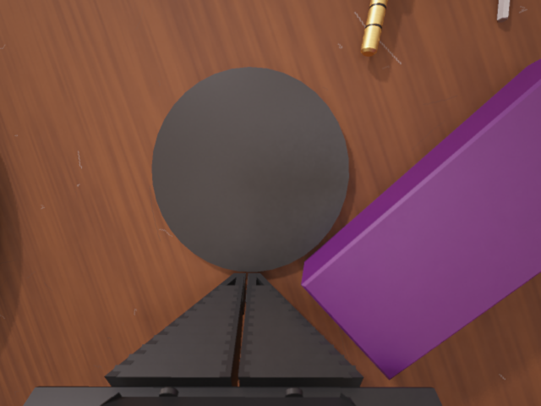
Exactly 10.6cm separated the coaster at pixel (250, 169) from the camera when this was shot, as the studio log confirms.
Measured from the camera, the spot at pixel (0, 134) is 13cm away.
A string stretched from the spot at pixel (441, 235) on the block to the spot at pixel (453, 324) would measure 2.6cm.
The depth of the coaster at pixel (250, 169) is 10.6cm.
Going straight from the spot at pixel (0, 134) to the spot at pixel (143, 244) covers 9.3cm.
